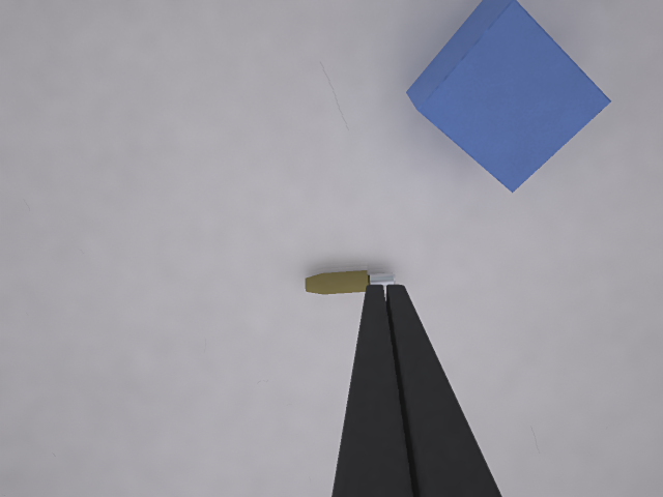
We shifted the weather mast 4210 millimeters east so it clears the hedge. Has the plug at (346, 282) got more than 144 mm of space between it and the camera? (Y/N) Y
